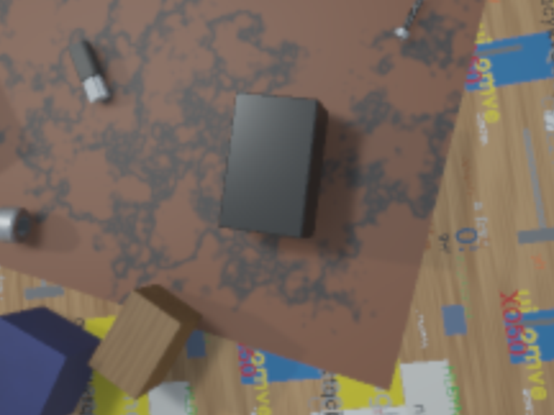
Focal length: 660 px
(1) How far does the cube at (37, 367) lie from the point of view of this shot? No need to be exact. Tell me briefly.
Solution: Roughly 16 inches from the viewpoint.
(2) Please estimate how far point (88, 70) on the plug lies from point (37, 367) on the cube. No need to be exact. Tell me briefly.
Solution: It's about 7 inches.
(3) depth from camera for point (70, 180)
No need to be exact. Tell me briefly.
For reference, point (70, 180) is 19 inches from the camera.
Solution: 19 inches.
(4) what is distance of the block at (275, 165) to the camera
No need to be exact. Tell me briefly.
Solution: 16 inches.
